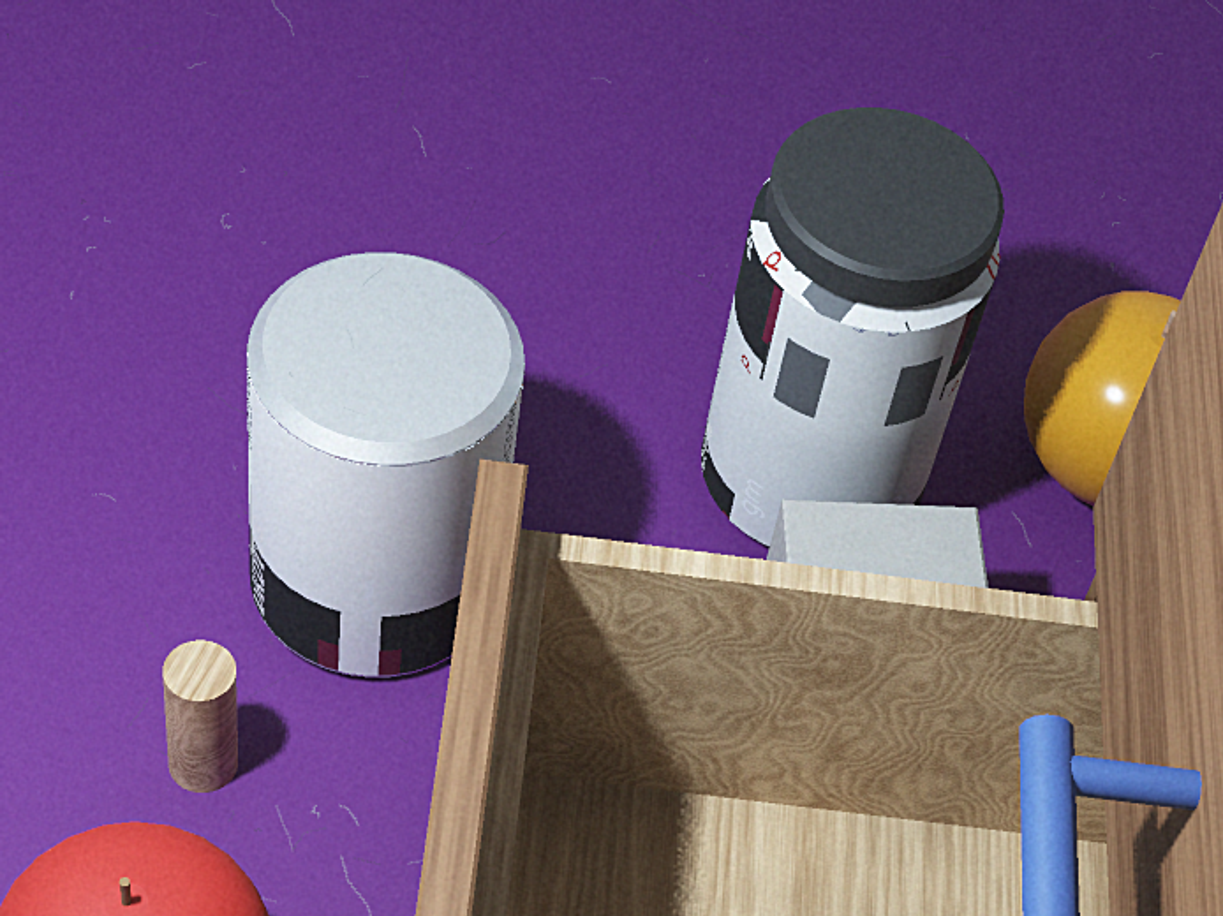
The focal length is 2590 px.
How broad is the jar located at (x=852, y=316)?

69 mm

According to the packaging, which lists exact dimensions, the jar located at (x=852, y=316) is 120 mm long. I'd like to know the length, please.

120 mm

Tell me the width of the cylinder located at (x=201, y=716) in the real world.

19 mm

